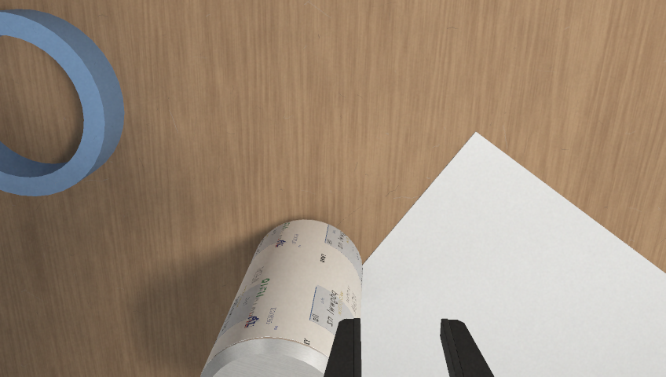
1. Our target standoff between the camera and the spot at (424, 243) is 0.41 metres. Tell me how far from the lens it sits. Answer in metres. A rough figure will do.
Approximately 0.32 metres.
